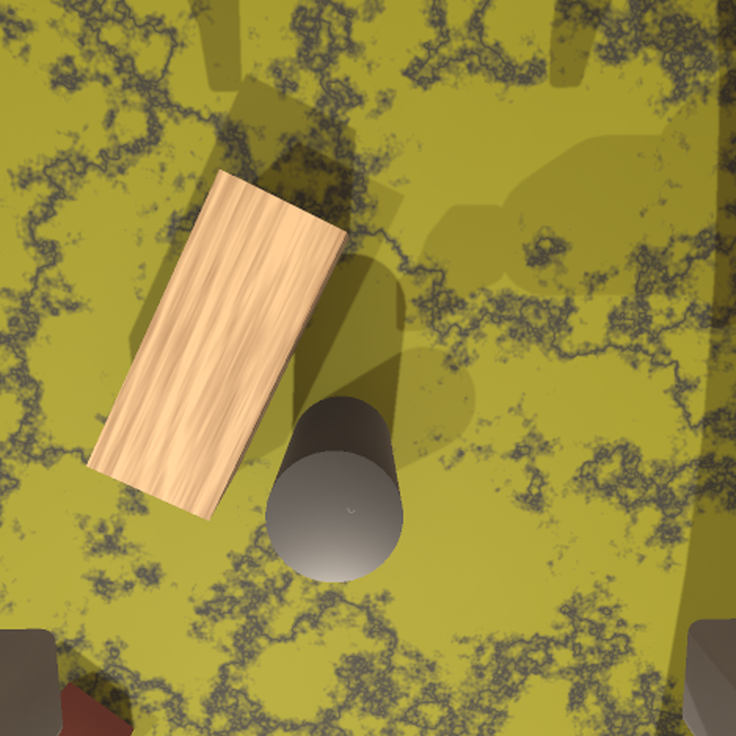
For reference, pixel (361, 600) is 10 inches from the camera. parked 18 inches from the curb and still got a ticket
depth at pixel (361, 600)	10 inches
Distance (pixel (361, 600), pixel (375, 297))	4.4 inches
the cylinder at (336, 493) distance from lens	6.9 inches
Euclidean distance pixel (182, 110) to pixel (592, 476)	7.5 inches
